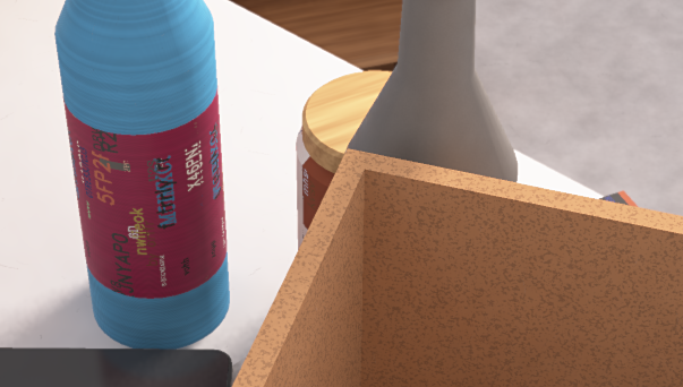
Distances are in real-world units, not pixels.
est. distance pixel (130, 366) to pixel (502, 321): 25.2 centimeters
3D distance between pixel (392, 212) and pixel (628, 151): 160.9 centimeters
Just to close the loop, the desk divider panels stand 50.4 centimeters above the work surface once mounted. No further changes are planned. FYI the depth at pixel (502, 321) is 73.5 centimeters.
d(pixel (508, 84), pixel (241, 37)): 139.6 centimeters
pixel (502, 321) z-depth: 73.5 centimeters
